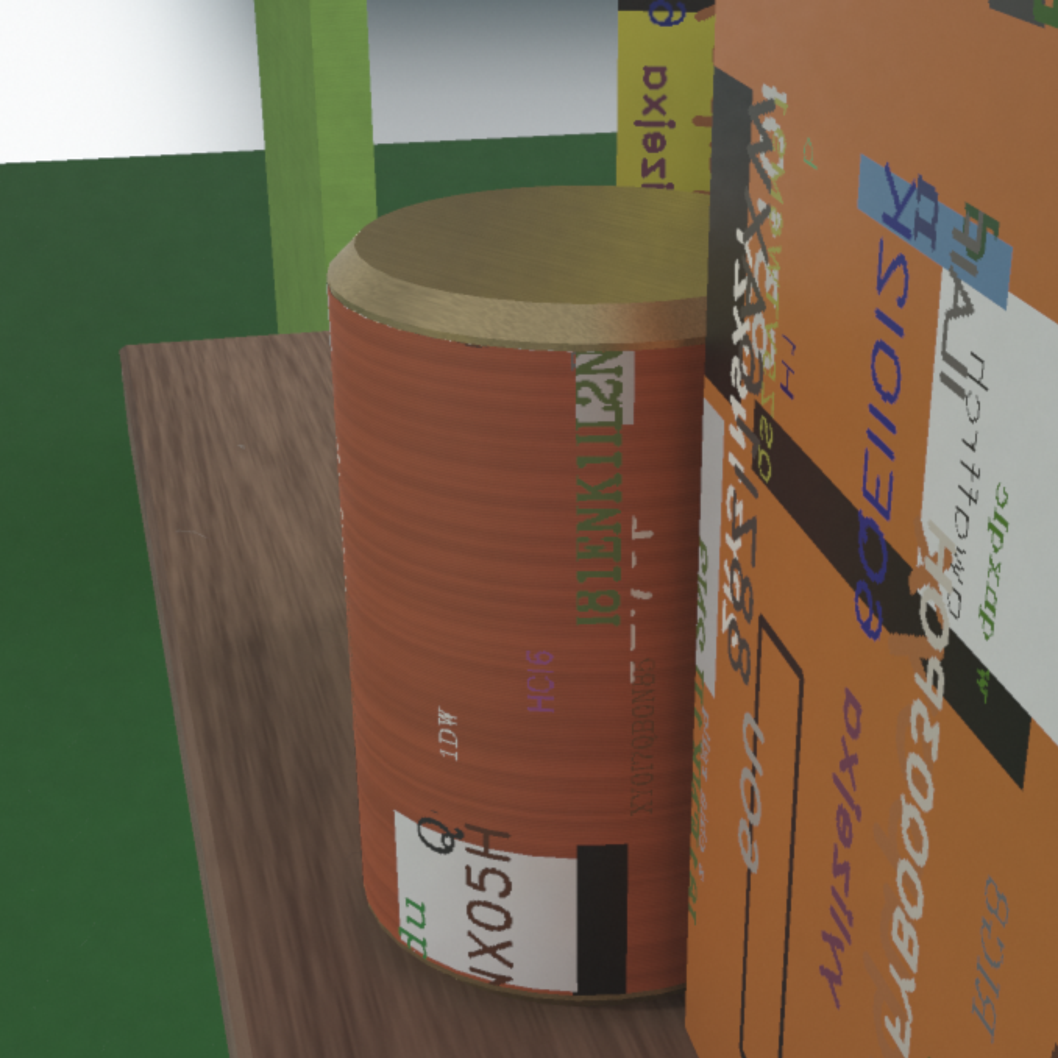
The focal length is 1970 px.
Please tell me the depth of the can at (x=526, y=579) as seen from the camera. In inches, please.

Around 10.5 inches.

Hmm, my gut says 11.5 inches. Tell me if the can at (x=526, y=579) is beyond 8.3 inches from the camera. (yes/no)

Yes

